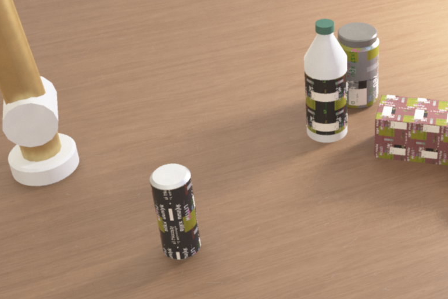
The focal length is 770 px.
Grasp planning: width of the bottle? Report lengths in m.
0.066 m
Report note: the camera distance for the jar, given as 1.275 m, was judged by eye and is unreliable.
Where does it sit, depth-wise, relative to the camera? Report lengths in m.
1.314 m
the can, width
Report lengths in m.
0.051 m
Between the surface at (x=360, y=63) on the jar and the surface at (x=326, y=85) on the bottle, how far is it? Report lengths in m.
0.111 m
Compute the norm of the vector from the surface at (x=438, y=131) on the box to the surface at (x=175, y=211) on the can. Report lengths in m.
0.429 m
